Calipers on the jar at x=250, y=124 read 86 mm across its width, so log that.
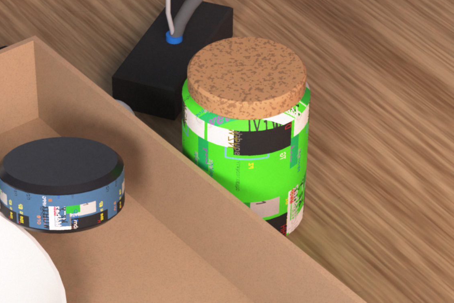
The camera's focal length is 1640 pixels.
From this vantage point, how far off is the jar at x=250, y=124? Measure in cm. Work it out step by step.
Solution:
Actual span ≈ 8.6 cm (from the question)
Edges: (182, 131), (307, 138)
Span in pixels = √((307 − 182)² + (138 − 131)²) = 125 px
Depth = focal length × actual span / span in pixels = 1640 × 8.6 / 125 = 112.8 cm
